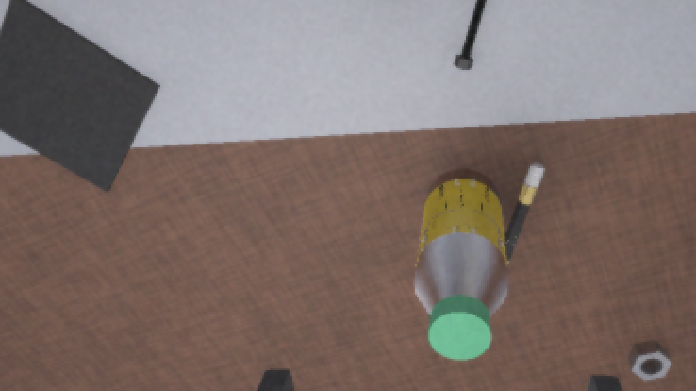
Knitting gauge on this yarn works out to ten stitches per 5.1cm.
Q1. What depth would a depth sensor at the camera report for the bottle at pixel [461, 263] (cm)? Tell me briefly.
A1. About 28.9cm.

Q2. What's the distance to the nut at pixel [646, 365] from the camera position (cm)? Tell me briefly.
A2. Around 41.8cm.

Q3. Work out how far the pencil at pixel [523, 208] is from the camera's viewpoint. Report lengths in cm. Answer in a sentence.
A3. I'd say 37.1cm.

